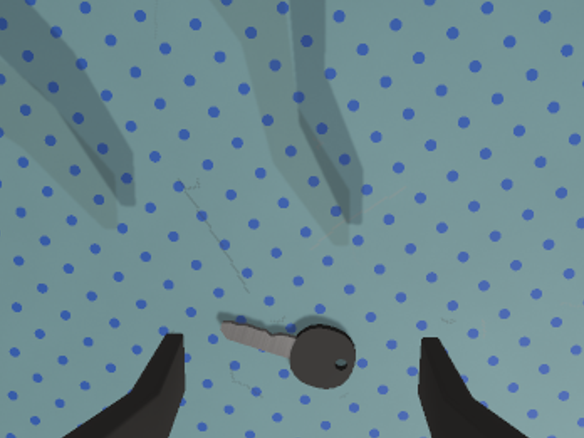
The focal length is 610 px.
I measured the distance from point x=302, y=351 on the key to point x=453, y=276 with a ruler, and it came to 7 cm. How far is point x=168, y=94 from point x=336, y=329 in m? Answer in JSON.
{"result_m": 0.118}
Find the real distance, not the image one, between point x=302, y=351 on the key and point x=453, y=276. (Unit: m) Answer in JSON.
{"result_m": 0.07}
